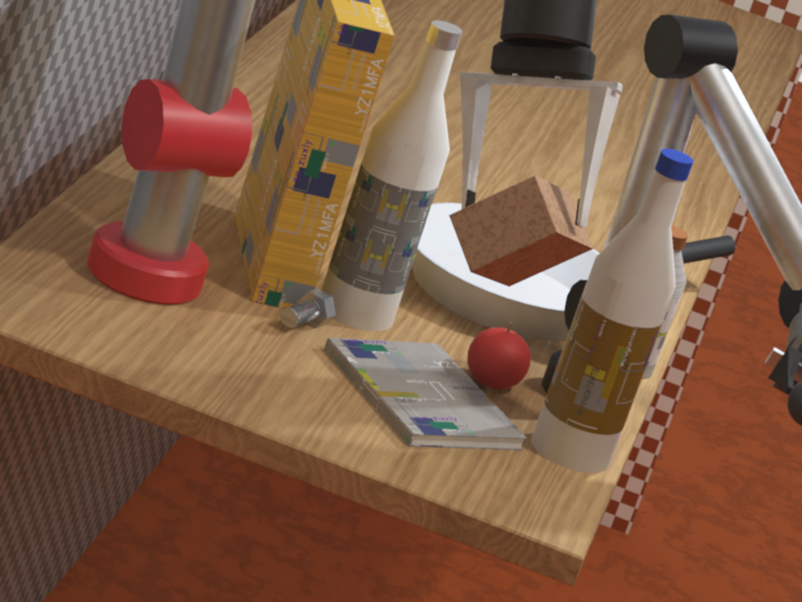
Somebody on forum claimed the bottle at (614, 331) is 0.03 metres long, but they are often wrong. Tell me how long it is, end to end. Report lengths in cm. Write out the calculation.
Distance from the camera: about 253.1 cm
Endpoints: (564, 467), (679, 151)
Apparent size = sqrt((679 - 564)^2 + (467 - 151)^2) = 336 px
Focal length: about 2840 px
True size = distance from the camera * apparent size / focal length = 253.1 * 336 / 2840 = 29.9 cm
